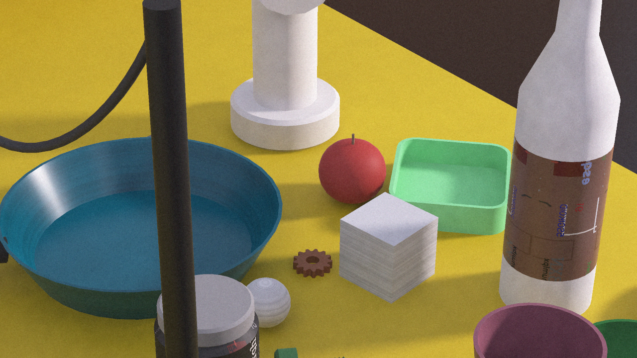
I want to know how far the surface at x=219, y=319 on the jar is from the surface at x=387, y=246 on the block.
224 mm
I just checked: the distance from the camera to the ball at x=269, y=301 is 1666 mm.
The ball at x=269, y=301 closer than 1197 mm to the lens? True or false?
false
